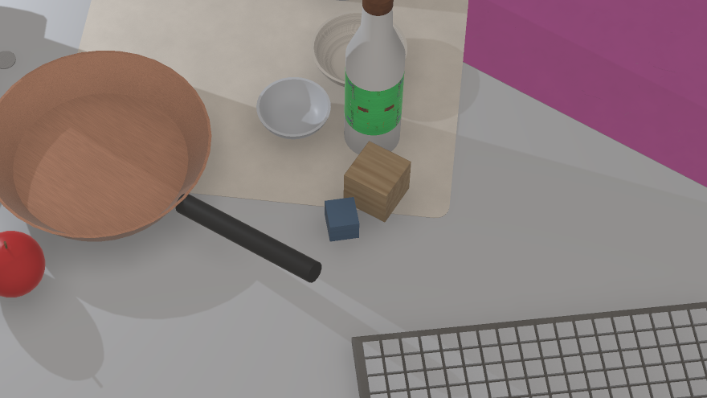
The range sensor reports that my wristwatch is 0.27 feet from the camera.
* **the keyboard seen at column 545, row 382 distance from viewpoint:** 5.1 feet
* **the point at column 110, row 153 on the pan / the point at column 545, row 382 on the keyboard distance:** 1.7 feet
